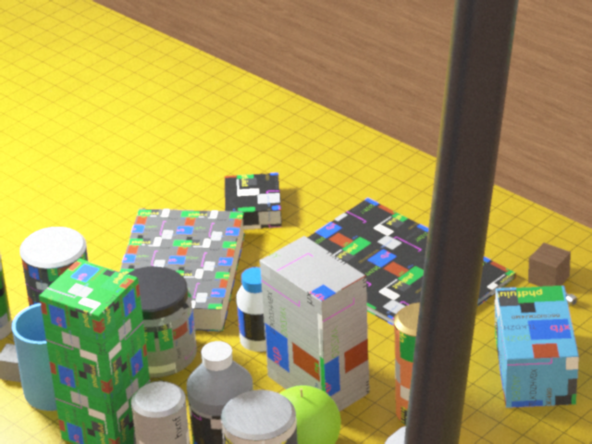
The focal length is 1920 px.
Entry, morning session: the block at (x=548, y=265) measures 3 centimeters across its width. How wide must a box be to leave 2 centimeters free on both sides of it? Going by the figure you gave, it's 7 centimeters.
